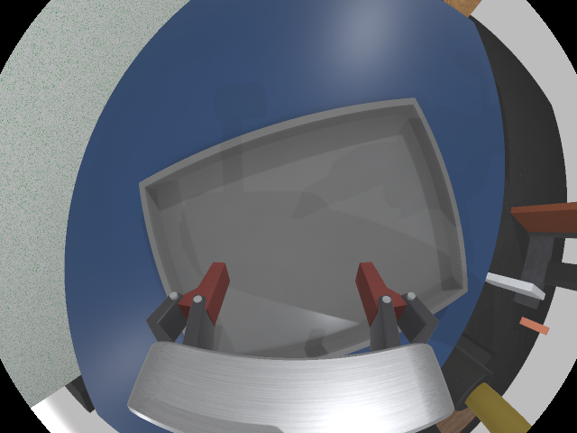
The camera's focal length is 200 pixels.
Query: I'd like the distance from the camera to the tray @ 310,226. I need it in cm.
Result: 16
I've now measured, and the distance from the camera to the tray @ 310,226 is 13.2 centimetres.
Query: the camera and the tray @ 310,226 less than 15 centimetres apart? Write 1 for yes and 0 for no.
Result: 1
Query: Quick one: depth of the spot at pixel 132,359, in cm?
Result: 13.7
